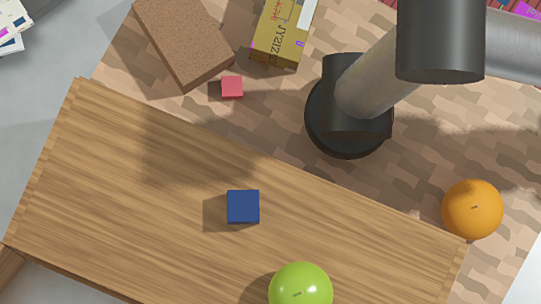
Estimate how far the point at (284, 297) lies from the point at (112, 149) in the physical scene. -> Close to 0.25 meters.
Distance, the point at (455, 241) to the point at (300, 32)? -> I get 0.36 meters.
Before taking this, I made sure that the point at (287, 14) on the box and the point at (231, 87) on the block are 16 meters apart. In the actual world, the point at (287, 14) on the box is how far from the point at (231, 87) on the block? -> Roughly 0.12 meters. The 16 meters figure must have the wrong number or unit.
